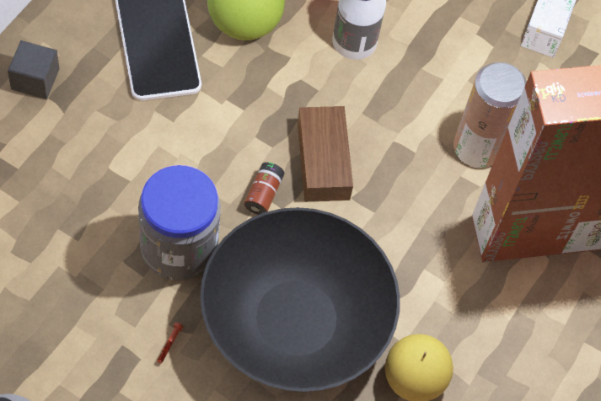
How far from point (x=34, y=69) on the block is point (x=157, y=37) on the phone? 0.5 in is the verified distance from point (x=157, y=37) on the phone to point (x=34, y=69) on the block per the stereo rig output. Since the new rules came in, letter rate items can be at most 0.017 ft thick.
That 0.5 in doesn't fit this picture. I'd estimate 0.5 ft.
